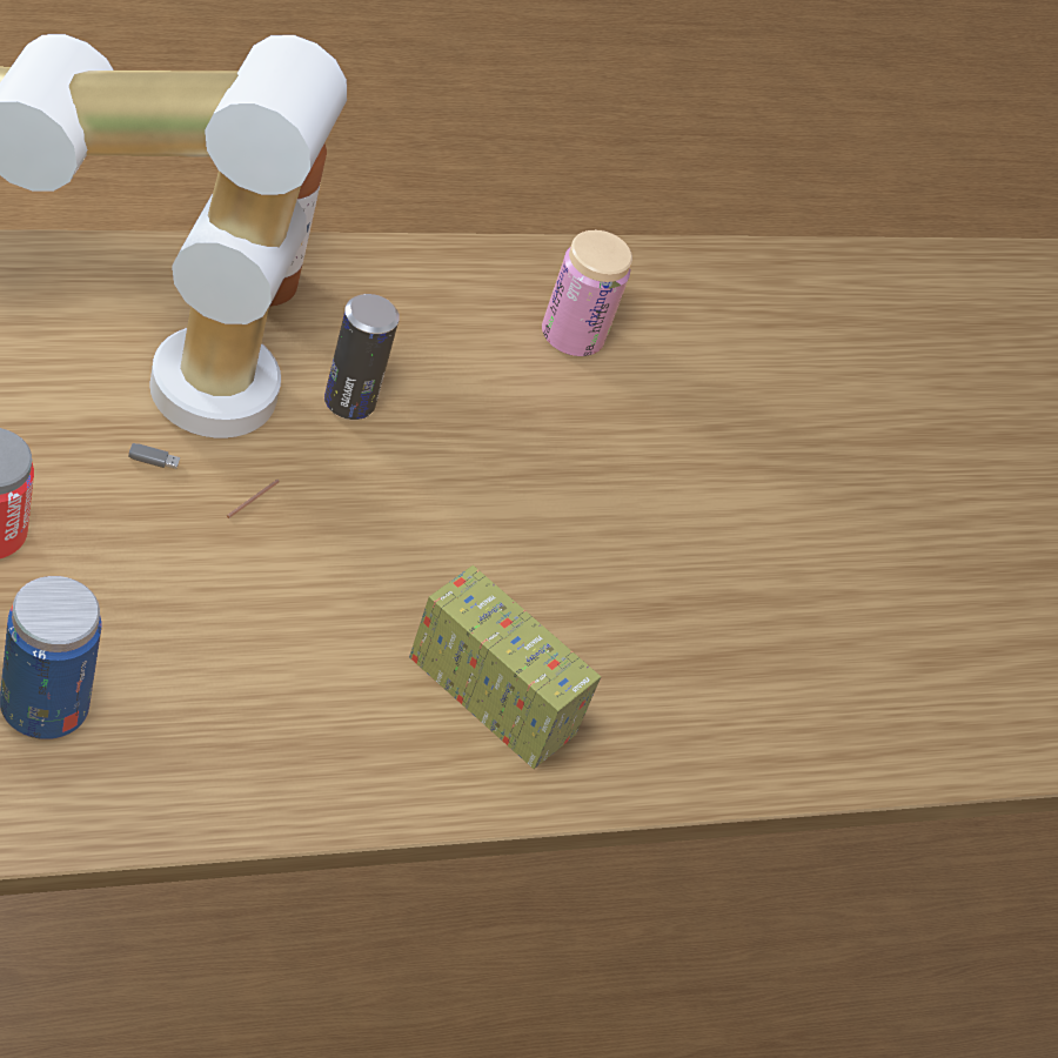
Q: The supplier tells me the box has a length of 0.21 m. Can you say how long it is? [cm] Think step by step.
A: Real size ≈ 21.0 cm (your figure)
Answer: 21.0 cm
